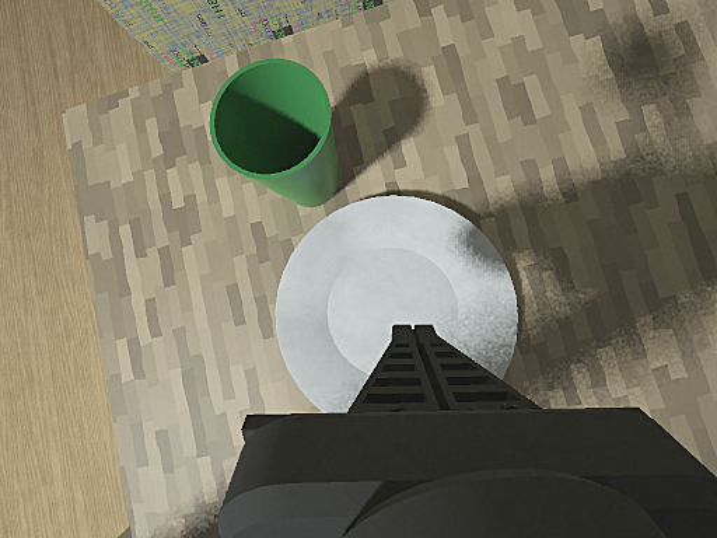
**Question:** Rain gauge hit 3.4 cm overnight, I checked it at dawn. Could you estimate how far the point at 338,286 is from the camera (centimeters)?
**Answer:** 24.1 cm

